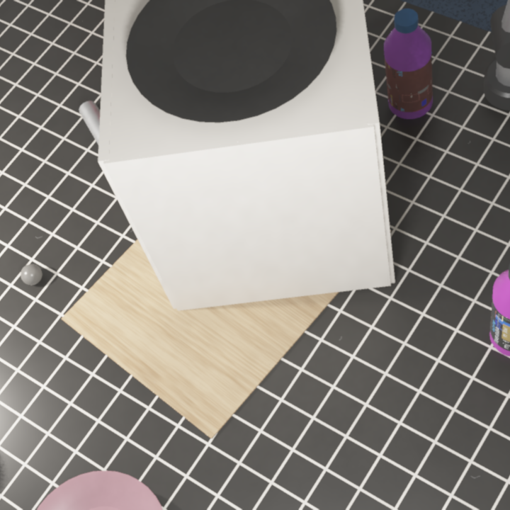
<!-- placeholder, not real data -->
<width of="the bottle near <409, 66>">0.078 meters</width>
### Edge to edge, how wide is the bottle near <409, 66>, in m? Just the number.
0.06

